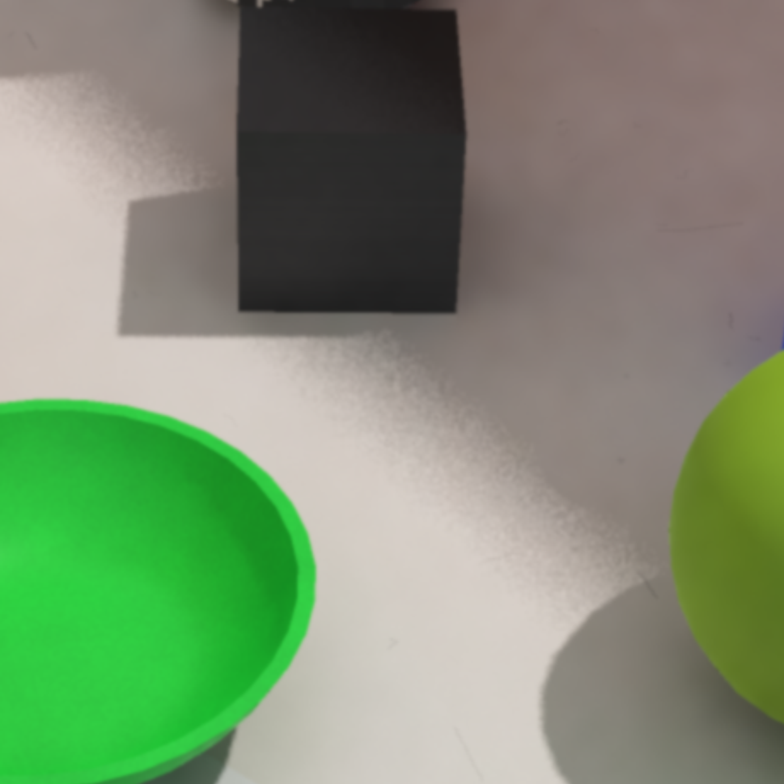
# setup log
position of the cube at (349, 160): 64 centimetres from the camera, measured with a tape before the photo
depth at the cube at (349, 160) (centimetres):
64
